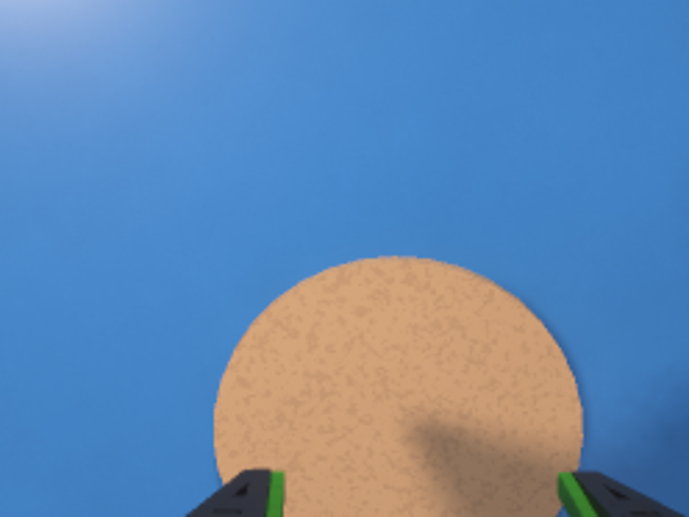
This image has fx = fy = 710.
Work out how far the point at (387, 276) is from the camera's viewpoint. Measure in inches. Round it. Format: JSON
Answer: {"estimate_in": 7}
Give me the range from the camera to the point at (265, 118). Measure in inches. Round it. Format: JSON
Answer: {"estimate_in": 6}
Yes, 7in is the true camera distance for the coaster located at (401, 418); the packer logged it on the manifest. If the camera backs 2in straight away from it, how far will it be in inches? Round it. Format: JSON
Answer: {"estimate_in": 9}
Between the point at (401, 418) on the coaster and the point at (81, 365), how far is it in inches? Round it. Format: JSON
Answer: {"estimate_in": 3}
